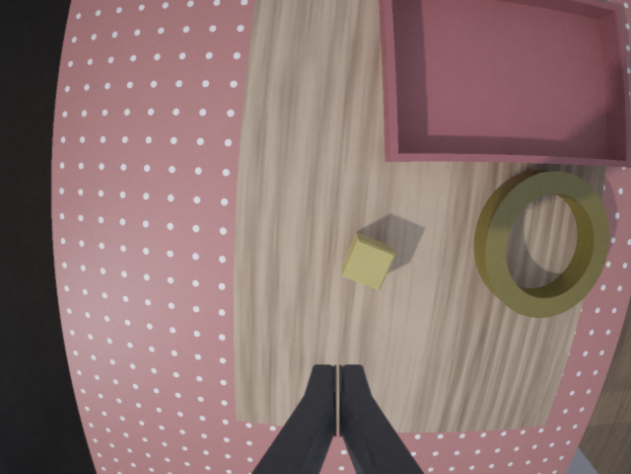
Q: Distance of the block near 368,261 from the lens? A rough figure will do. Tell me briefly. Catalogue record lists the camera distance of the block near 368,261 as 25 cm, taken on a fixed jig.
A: I'll go with the given 25 cm.
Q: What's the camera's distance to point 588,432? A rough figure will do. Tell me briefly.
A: 124 cm from the camera.
